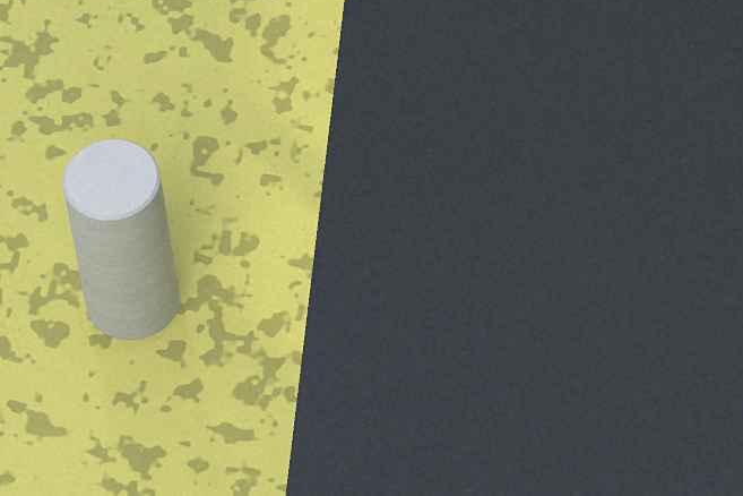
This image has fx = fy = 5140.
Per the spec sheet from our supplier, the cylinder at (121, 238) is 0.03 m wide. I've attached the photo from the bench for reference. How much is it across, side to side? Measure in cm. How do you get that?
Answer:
Physical span = 3.0 cm (your figure)
There's nothing to calculate: the width is 3.0 cm.
